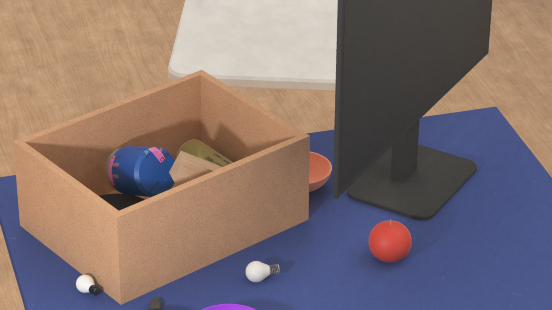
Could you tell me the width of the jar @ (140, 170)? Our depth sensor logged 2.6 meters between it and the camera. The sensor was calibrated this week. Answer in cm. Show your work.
Depth = 260.0 cm (from the question)
Edge pixels: (138, 195), (141, 146)
Apparent span = sqrt((141 - 138)**2 + (195 - 146)**2) = 49 px
Focal length ~ 1850 px
Real span = depth * apparent span / focal length = 260.0 * 49 / 1850 = 6.9 cm
